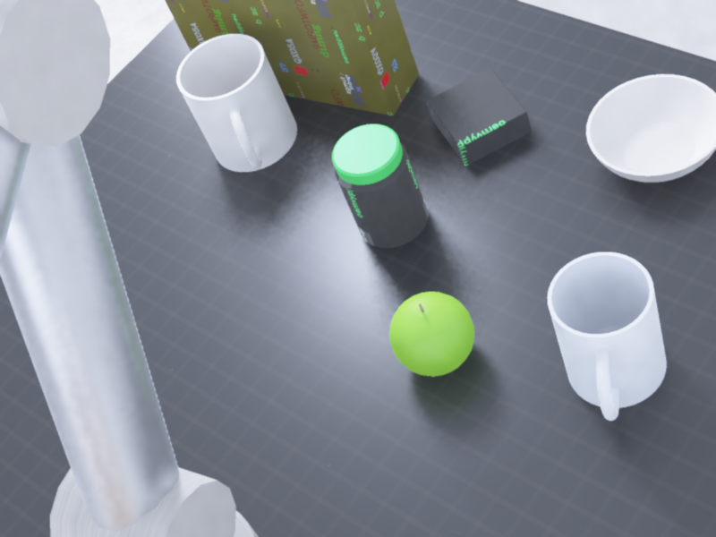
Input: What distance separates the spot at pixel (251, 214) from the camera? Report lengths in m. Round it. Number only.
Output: 1.3
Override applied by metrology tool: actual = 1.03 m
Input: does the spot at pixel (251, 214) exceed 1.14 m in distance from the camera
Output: no
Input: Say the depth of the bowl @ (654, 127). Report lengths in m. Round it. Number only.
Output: 0.97
